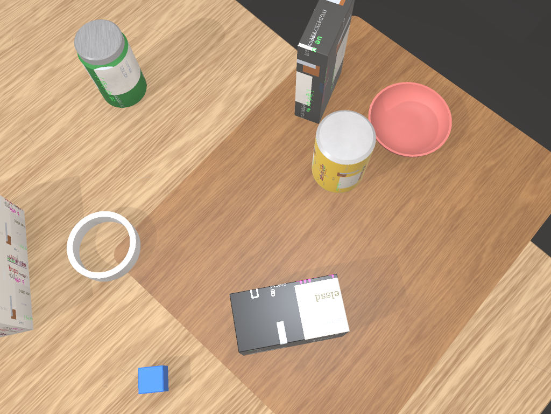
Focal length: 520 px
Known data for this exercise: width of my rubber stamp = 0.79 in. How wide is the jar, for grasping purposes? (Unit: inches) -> ~2.6 in.
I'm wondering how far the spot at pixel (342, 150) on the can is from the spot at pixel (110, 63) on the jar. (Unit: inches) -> ~12.7 in.
